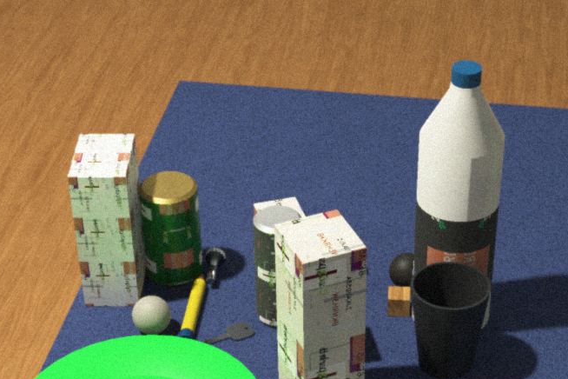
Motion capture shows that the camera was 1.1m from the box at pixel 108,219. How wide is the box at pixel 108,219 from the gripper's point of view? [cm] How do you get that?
Distance = 110.0 cm (your figure)
Edge pixels: (74, 222), (140, 217)
Size in pixels = sqrt((140 - 74)^2 + (222 - 217)^2) = 66 px
Focal length ≈ 1390 px
Physical size = distance * size in pixels / focal length = 110.0 * 66 / 1390 = 5.2 cm
